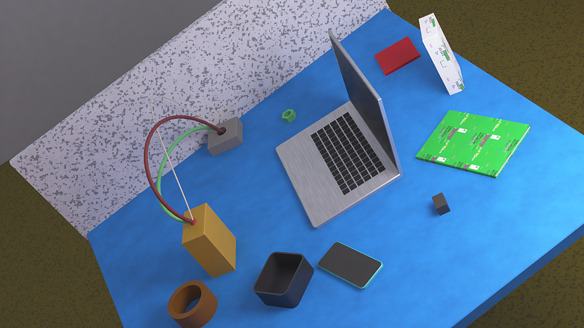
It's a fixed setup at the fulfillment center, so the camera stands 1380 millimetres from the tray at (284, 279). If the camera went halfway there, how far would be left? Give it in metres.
0.69 metres

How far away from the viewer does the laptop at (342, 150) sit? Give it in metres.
approx. 1.52 metres

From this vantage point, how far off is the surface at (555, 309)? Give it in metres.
approx. 1.74 metres

